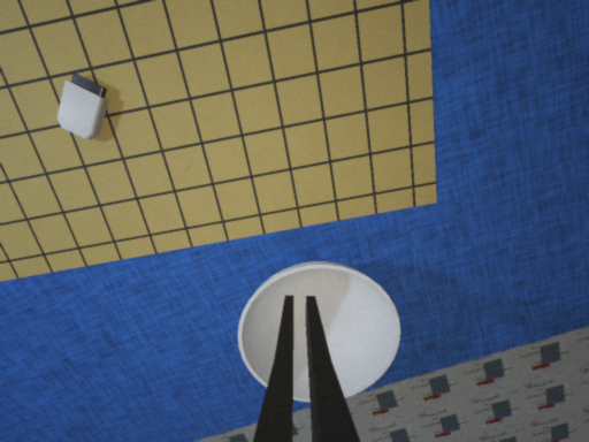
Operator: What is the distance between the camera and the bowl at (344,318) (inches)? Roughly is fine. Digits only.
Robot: 10
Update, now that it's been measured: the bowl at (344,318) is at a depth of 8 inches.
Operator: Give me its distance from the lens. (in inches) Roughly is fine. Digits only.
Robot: 8
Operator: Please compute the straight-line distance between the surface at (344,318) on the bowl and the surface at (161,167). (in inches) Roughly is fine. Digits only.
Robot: 7
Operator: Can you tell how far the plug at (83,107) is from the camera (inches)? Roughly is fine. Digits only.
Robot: 6
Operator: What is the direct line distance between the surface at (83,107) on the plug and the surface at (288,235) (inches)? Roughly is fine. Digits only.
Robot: 6
